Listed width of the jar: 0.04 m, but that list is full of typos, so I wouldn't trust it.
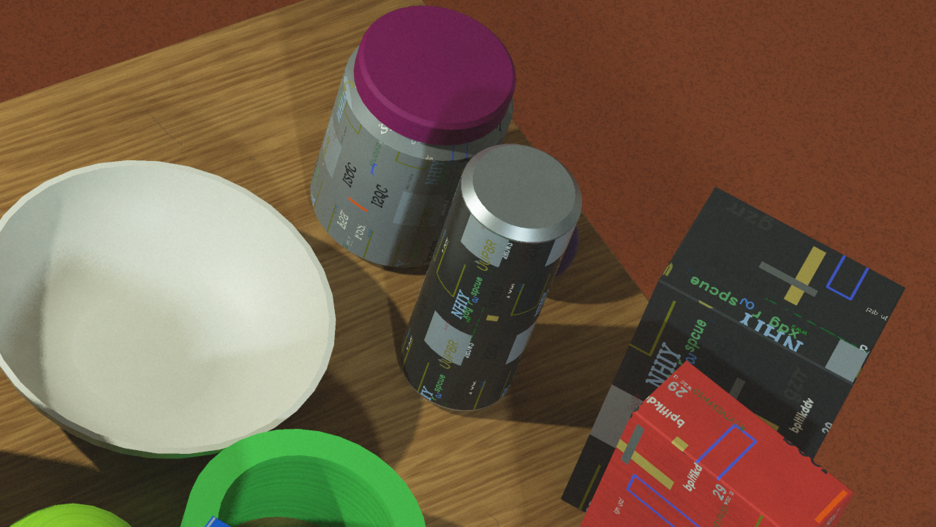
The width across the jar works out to 0.07 m.
